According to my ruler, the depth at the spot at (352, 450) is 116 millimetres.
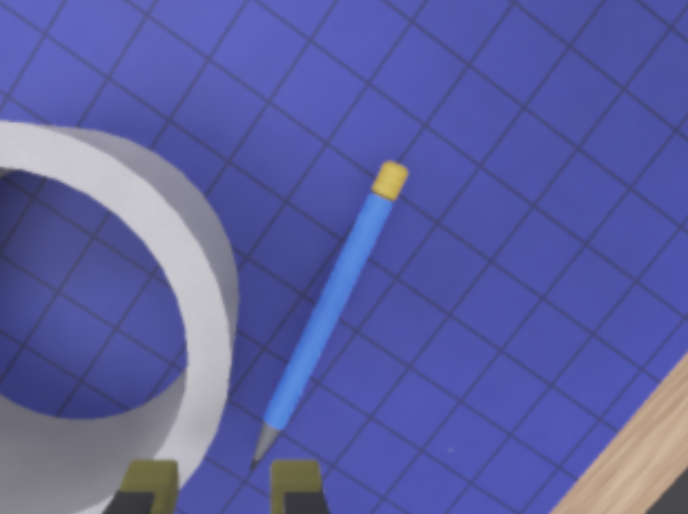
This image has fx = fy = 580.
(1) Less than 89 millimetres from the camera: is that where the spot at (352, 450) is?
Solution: no
